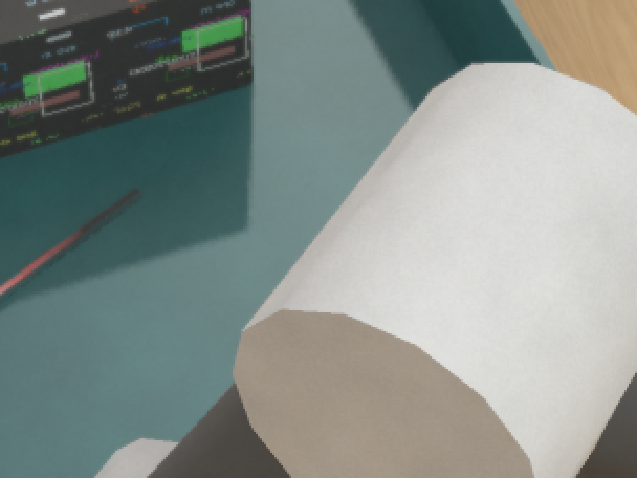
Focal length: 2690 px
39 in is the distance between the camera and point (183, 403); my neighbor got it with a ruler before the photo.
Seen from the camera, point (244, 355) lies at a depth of 22.4 in.
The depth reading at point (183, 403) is 39 in.
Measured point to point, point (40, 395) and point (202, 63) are 6.3 in apart.
